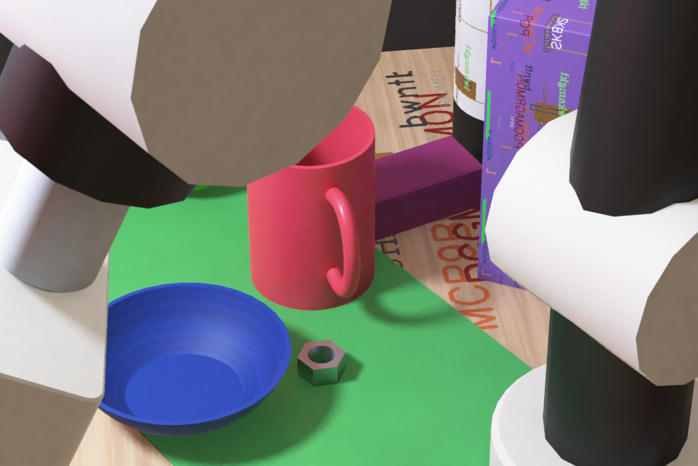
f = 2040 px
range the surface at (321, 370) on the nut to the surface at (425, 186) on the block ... 0.18 metres.
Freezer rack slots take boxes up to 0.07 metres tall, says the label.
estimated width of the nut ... 0.03 metres.
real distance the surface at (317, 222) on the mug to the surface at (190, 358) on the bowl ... 0.11 metres.
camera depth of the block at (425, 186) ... 1.33 metres.
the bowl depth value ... 1.24 metres.
